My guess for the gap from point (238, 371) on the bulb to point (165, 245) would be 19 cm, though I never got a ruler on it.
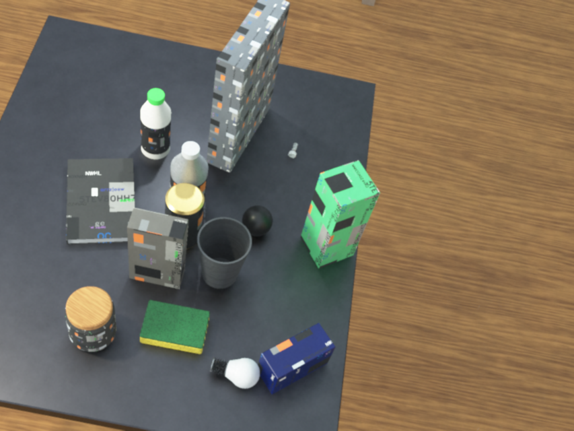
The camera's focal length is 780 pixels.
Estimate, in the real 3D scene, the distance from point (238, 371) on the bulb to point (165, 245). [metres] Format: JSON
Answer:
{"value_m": 0.23}
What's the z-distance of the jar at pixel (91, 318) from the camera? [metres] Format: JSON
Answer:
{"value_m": 1.21}
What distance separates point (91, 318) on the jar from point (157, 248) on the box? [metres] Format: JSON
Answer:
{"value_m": 0.15}
